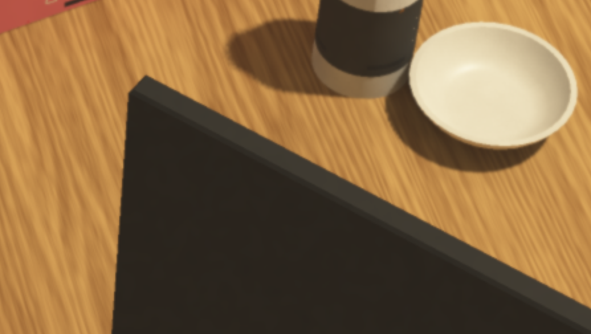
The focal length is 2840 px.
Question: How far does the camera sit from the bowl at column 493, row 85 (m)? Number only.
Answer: 1.342

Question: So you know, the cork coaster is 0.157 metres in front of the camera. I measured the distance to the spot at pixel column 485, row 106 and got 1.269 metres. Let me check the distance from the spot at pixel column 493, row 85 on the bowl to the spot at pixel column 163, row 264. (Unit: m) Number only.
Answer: 0.57

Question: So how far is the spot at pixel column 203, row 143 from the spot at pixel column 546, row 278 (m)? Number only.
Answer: 0.544

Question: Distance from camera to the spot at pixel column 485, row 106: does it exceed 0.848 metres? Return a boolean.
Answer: True

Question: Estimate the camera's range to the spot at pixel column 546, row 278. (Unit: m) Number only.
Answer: 1.21

